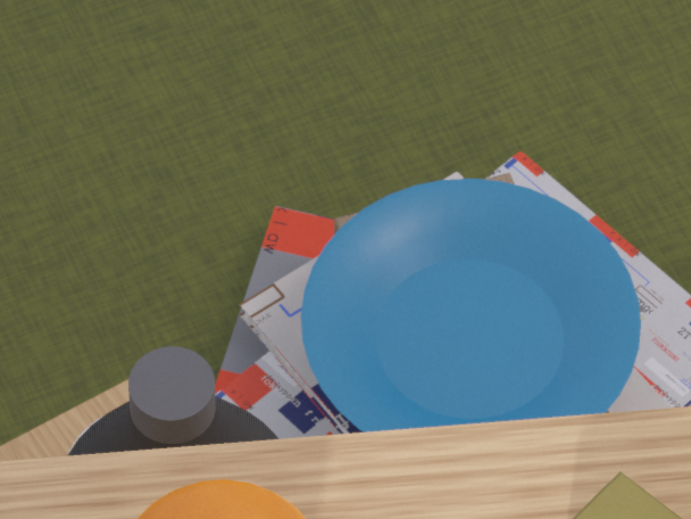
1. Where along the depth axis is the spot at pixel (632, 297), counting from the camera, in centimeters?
174 cm.
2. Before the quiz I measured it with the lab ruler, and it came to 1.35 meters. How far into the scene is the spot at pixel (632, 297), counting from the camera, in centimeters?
135 cm, going by the figure you gave.
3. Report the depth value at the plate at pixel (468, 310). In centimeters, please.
136 cm.
